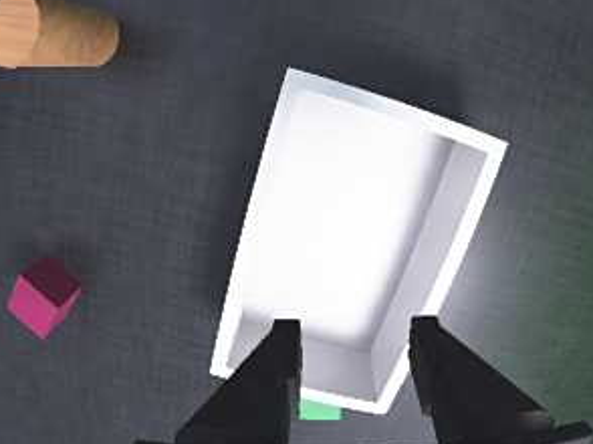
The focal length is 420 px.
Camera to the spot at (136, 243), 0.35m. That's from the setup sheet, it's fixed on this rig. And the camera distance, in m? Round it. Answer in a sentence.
It's 0.35m away.

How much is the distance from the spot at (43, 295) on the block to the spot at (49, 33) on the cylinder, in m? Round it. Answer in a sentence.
It comes to 0.22m.

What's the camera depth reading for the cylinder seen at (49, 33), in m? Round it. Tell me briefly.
Depth: 0.21m.

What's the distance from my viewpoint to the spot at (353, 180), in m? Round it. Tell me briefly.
Depth: 0.32m.

